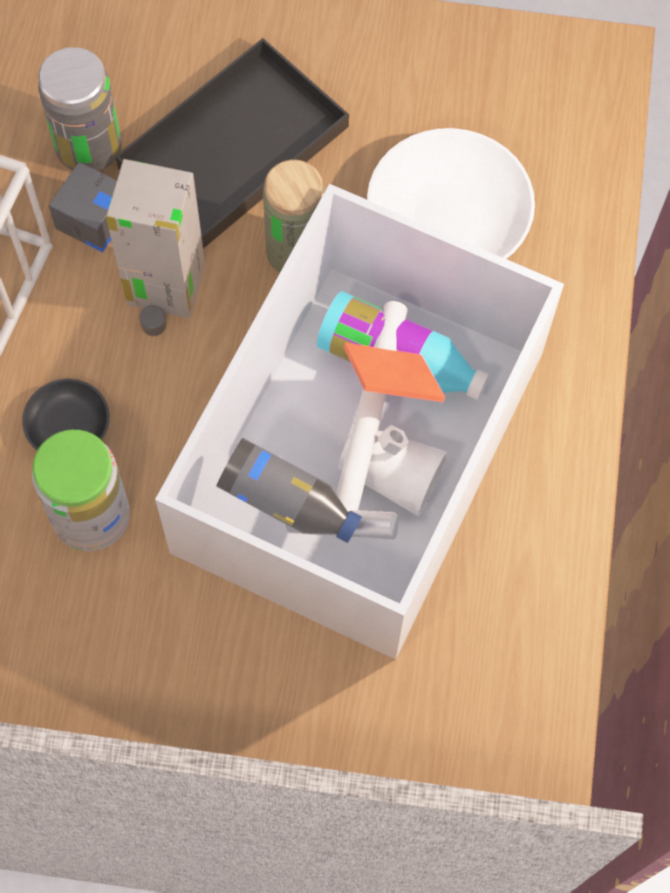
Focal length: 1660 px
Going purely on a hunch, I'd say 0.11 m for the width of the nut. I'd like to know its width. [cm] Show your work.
Depth ≈ 168.2 cm
Edge pixels: (384, 431), (402, 449)
Size in the image = √((402 - 384)² + (449 - 431)²) = 25 px
Physical size = depth × size in the image / focal length = 168.2 × 25 / 1660 = 2.5 cm
